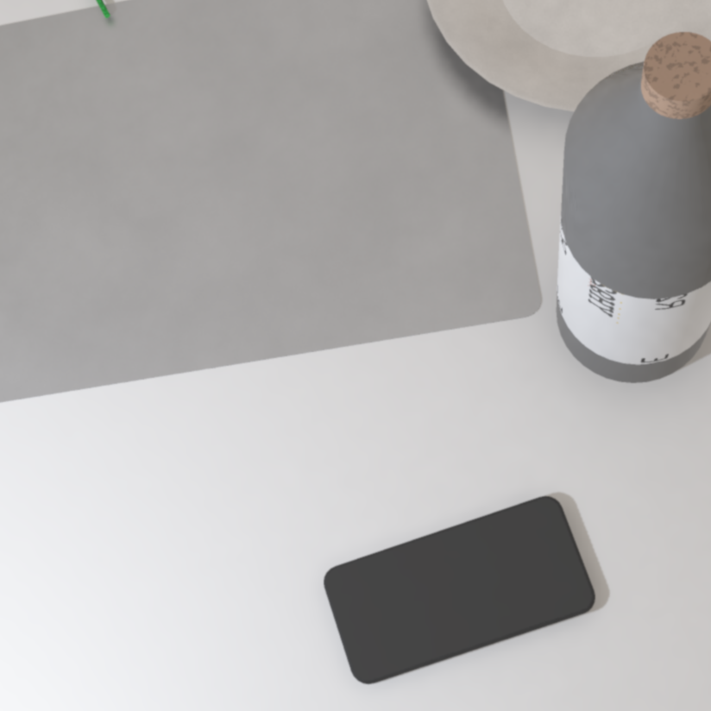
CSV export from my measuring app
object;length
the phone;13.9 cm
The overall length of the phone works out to 13.9 cm.
